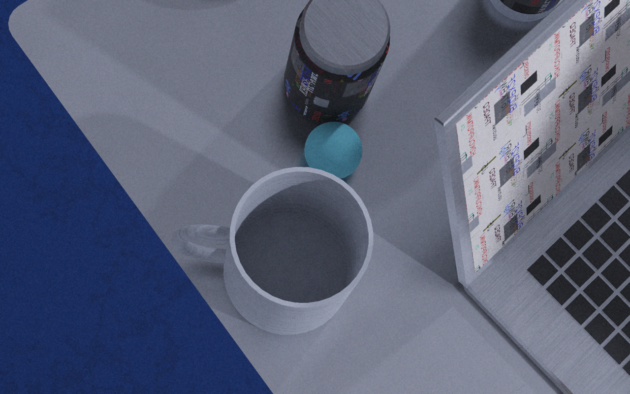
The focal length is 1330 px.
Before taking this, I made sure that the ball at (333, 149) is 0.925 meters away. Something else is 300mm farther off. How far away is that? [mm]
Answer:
1225mm
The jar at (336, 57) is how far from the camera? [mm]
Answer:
about 861mm
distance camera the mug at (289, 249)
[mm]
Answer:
about 942mm
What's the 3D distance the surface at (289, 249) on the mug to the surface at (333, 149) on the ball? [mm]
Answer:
about 78mm
